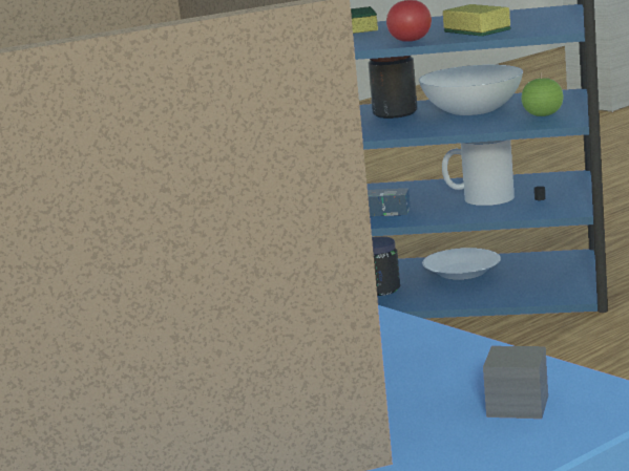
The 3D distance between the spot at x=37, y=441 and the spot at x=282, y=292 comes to 4.9 in.
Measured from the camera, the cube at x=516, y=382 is 28 in away.
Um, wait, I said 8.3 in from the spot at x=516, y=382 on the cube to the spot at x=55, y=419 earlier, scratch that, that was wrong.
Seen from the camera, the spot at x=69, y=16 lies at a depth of 32.4 in.
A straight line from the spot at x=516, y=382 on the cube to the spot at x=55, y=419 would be 9 in long.
